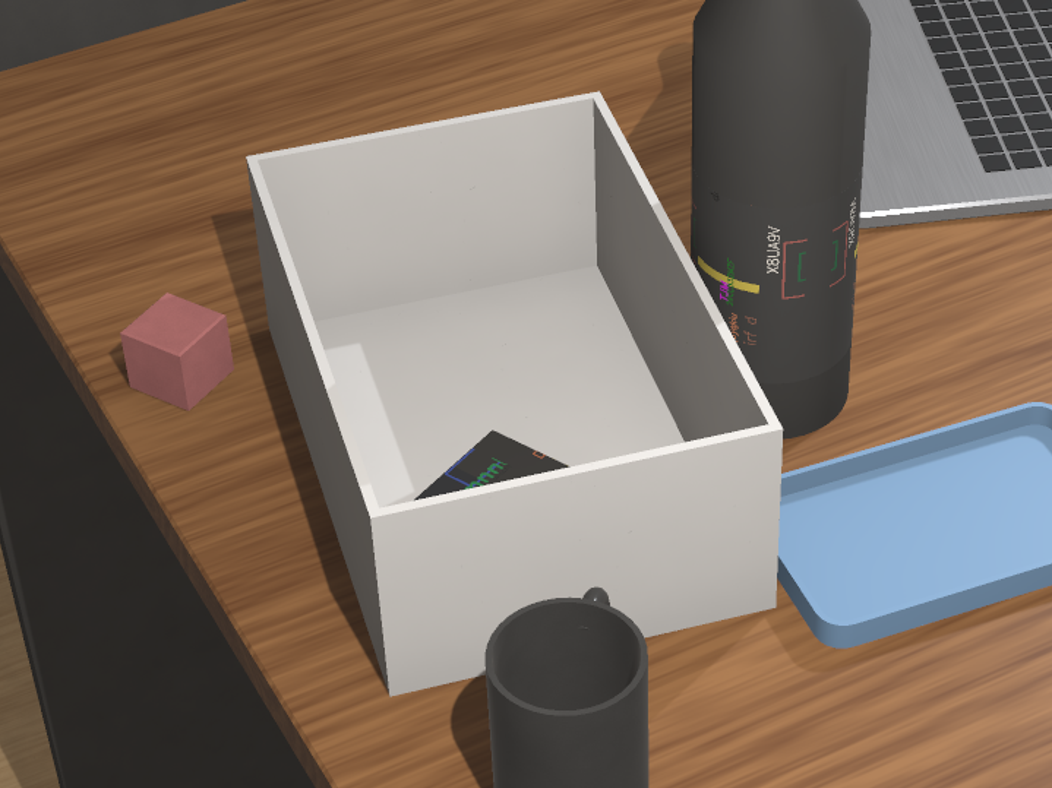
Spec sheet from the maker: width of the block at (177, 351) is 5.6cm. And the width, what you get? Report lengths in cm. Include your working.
Actual span = 5.6 cm (from the question)
No estimate is needed, so the answer is 5.6 cm.
